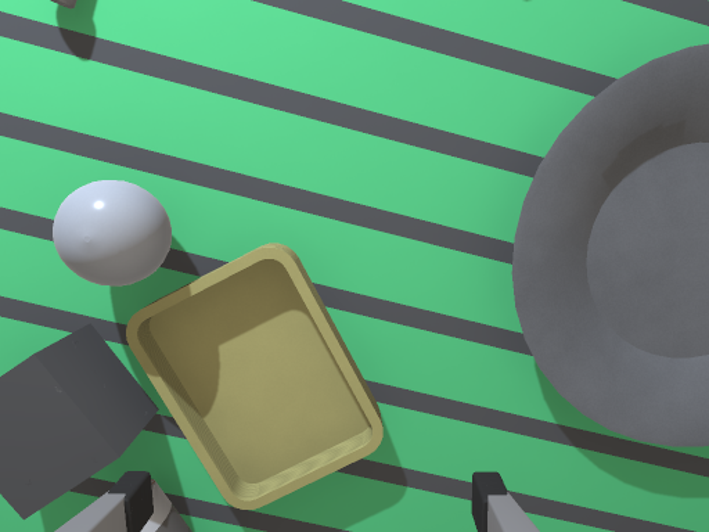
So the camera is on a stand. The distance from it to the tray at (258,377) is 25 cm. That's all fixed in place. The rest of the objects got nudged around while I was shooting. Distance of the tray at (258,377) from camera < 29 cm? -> Yes.
